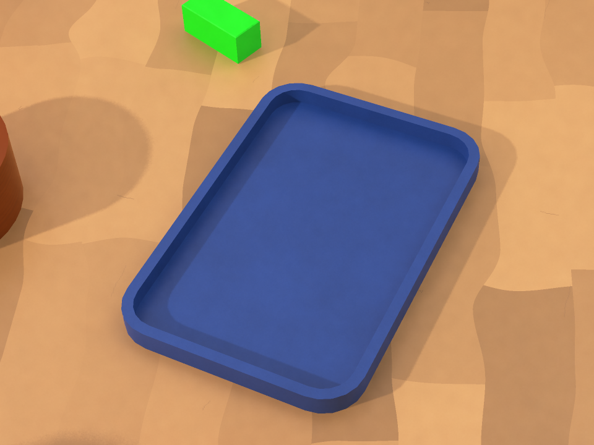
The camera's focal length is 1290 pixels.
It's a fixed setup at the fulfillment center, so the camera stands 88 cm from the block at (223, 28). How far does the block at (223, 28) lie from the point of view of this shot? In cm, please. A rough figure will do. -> 88 cm.
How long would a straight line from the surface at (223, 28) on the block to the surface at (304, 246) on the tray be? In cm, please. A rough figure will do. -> 19 cm.
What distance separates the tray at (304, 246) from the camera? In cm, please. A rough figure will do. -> 78 cm.
